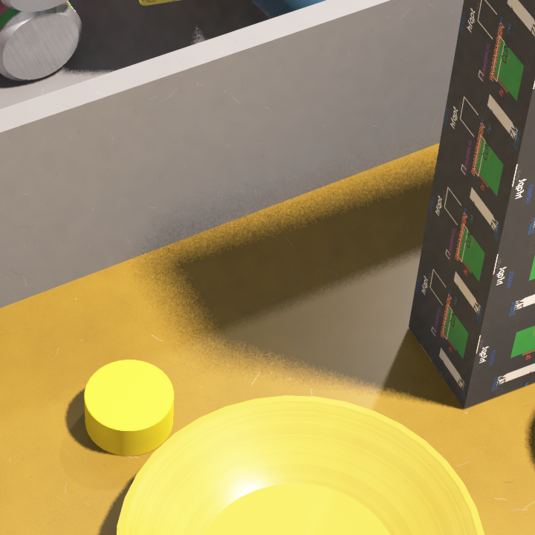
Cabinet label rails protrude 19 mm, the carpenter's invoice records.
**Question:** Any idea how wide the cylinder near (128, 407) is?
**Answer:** The cylinder near (128, 407) has a width of 41 mm.

